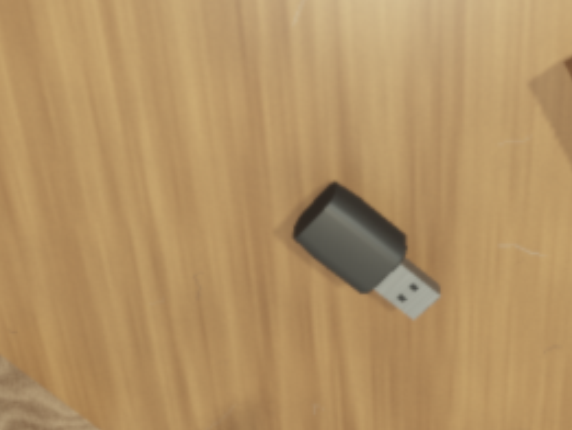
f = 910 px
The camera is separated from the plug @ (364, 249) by 7 inches.
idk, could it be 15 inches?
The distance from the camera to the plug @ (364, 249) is 7 inches.
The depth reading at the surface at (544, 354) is 7.8 inches.
